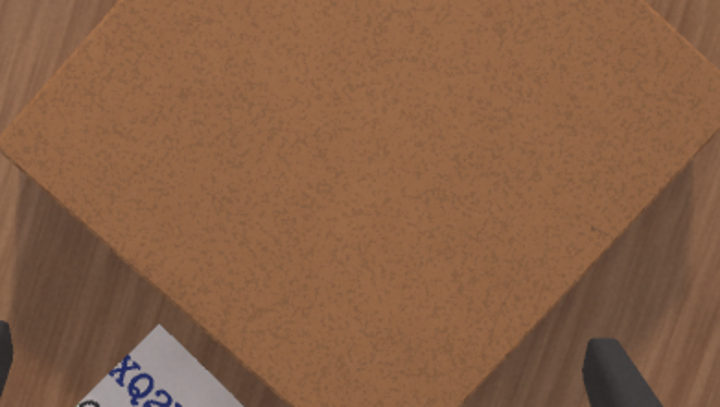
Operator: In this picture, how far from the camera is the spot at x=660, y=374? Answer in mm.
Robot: 230 mm.
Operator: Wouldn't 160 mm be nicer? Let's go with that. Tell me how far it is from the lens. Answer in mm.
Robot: 230 mm.
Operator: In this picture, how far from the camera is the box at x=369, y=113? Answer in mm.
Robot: 191 mm.
